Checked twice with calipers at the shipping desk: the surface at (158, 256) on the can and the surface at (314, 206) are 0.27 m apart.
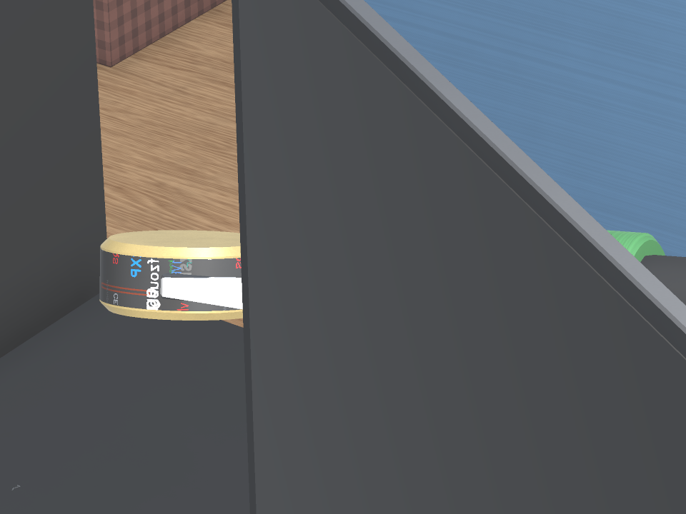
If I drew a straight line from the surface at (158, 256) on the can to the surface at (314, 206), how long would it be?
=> 0.27 m
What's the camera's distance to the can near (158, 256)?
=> about 1.293 m
